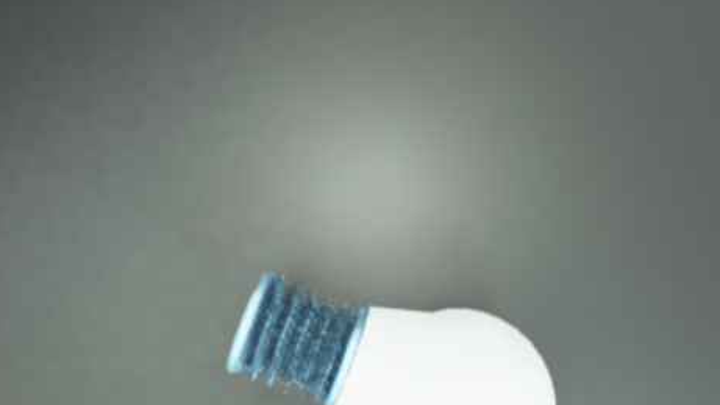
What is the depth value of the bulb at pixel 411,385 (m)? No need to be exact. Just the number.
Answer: 0.14
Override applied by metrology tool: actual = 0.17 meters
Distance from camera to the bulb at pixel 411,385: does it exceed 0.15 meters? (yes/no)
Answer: yes
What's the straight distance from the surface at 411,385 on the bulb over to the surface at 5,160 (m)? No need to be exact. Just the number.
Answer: 0.15
